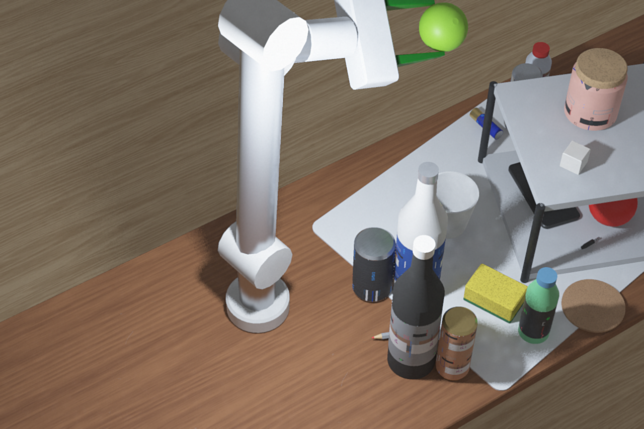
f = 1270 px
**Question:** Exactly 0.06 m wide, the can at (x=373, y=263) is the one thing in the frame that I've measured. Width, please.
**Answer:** 0.06 m

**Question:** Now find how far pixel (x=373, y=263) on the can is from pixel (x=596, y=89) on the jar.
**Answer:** about 0.42 m

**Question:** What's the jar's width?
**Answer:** about 0.08 m

